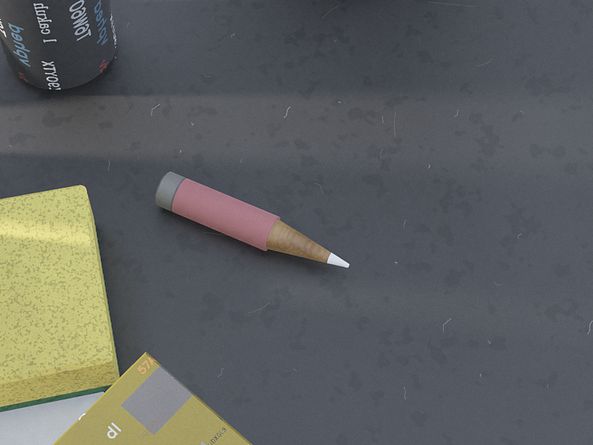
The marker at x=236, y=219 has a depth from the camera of 575 mm.
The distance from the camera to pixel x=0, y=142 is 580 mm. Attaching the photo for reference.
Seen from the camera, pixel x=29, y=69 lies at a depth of 577 mm.
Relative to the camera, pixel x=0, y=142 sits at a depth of 580 mm.
